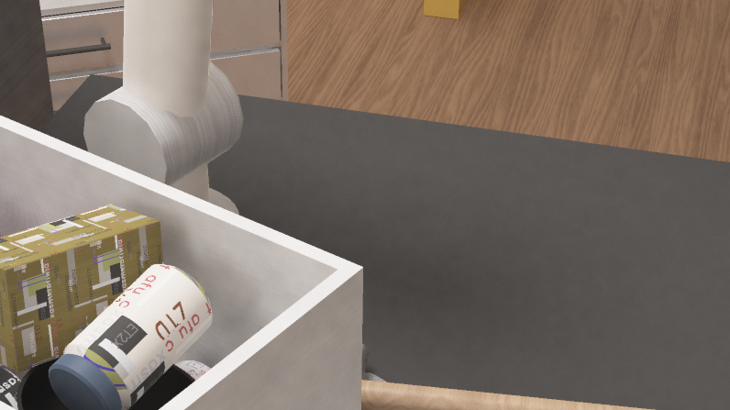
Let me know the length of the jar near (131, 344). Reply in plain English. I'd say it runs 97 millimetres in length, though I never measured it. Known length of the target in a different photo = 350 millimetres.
I make the jar near (131, 344) about 123 millimetres.
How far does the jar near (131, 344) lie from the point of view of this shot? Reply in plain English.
989 millimetres.
